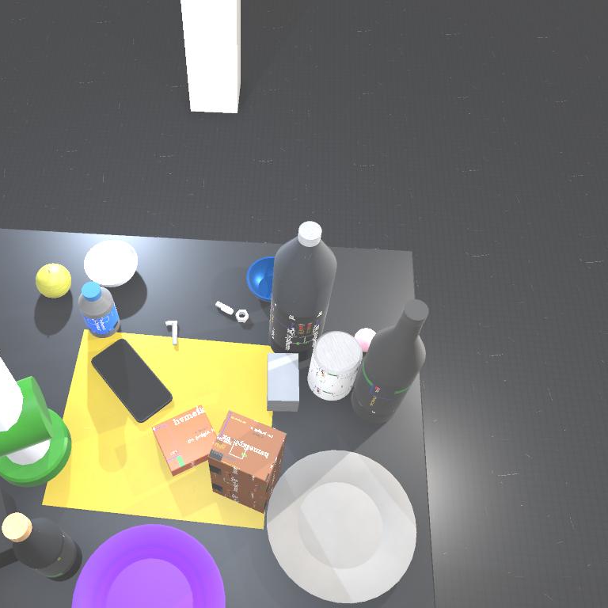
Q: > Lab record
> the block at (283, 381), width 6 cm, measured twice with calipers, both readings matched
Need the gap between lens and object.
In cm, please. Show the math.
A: Physical size = 6.0 cm (as stated)
Endpoints: (267, 382), (298, 382)
Apparent size = 298 - 267 = 31 px
Focal length ≈ 670 px
Depth = focal length * physical size / apparent size = 670 * 6.0 / 31 = 129.7 cm
